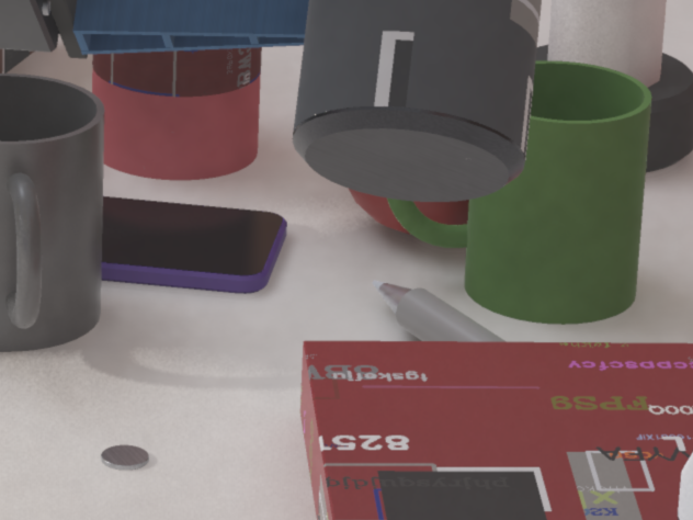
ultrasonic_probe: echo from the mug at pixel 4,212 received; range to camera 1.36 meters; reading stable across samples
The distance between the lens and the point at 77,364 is 1.37 meters.
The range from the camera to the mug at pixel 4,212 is 1.36 meters.
